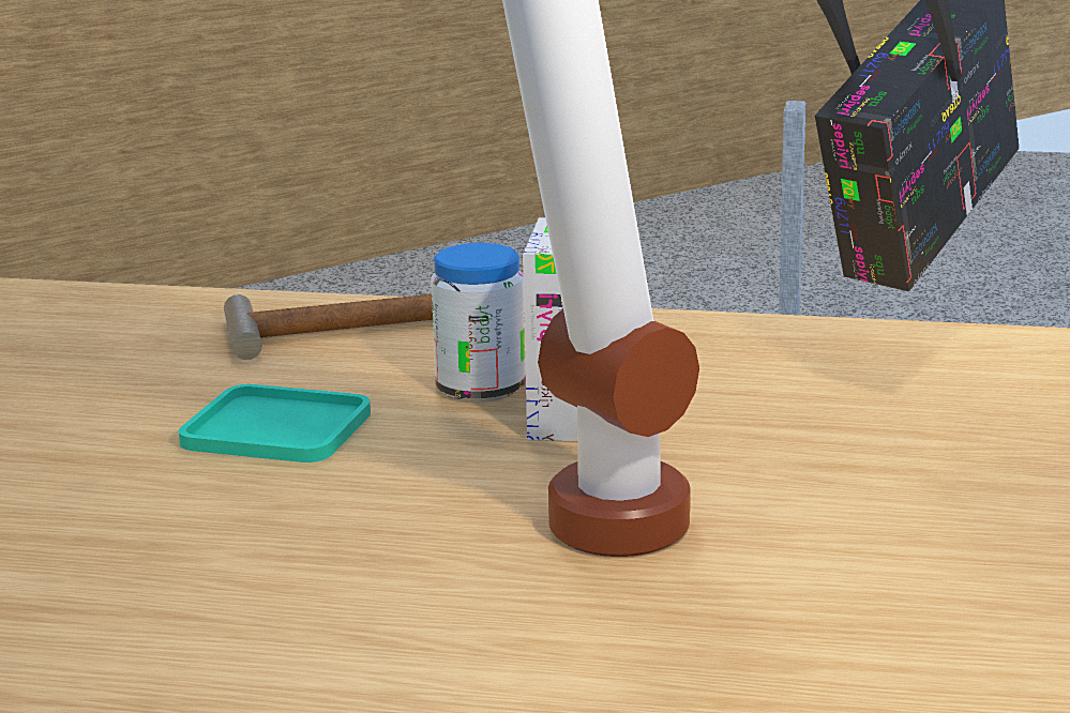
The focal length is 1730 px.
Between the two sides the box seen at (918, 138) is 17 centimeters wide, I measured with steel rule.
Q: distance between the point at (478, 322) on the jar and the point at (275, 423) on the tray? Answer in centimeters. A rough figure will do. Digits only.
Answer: 14
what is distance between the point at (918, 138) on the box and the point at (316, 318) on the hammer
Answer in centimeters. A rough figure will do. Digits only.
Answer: 47
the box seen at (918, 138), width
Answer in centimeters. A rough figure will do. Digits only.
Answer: 17
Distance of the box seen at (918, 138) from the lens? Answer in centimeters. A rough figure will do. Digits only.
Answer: 97
